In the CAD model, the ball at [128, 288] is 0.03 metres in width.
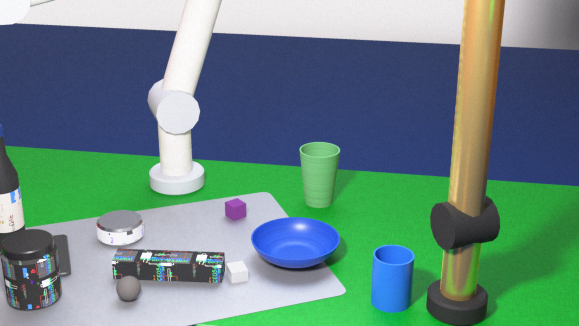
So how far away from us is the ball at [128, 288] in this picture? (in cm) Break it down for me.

Real size ≈ 3.0 cm (as stated)
Opposite edges: (119, 296), (137, 279)
Apparent size = √((137 - 119)² + (296 - 279)²) = 25 px
Focal length ≈ 840 px
Distance = focal length · real size / apparent size = 840 · 3.0 / 25 = 100.8 cm
